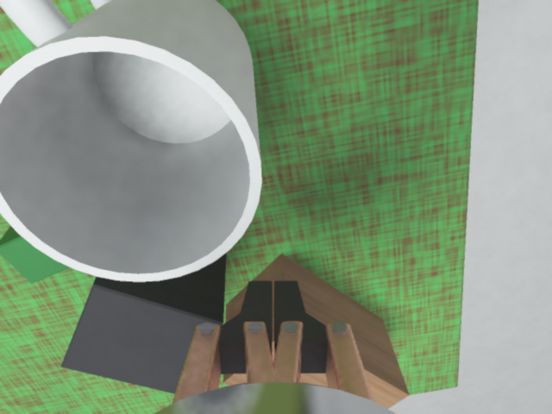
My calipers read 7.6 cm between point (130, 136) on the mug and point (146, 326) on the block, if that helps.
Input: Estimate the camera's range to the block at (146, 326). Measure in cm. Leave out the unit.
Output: 17.1
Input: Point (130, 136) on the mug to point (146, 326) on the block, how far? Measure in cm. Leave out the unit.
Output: 7.6
